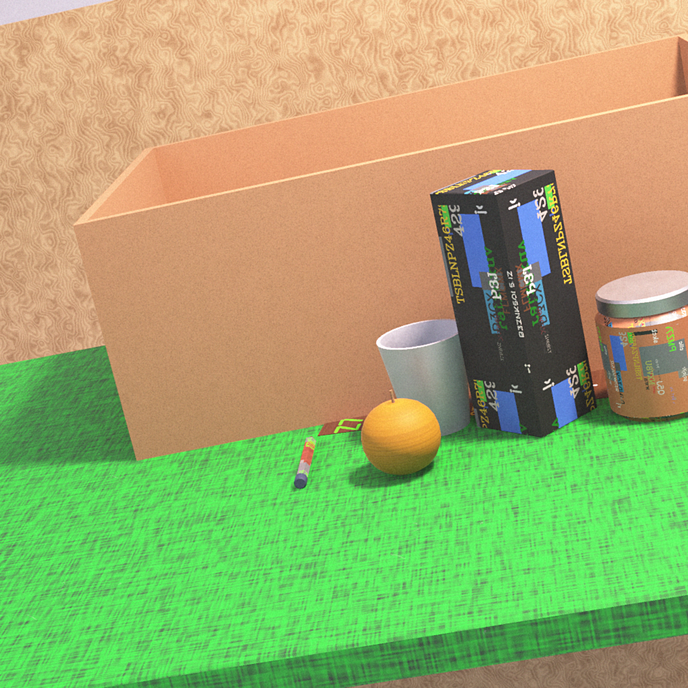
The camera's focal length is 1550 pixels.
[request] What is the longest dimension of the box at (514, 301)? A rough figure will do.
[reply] close to 22 centimetres
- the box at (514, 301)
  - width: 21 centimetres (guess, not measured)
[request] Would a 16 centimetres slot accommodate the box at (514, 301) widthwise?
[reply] yes
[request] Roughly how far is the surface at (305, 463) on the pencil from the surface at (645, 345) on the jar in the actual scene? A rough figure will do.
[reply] I get 29 centimetres.
